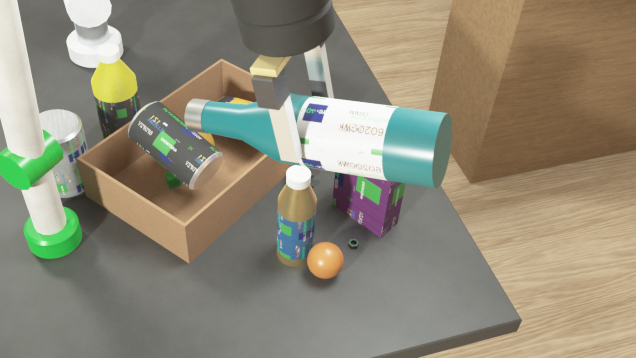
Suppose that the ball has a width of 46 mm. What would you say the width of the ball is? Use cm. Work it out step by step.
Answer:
Physical span = 4.6 cm (as stated)
There's nothing to calculate: the width is 4.6 cm.
